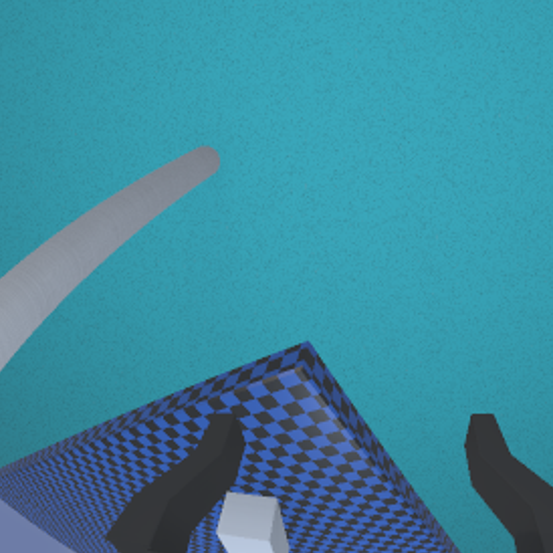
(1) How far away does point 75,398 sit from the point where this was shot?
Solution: ~184cm
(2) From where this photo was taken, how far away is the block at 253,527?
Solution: ~30cm
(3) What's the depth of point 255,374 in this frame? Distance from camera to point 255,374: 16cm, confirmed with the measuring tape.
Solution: 16cm
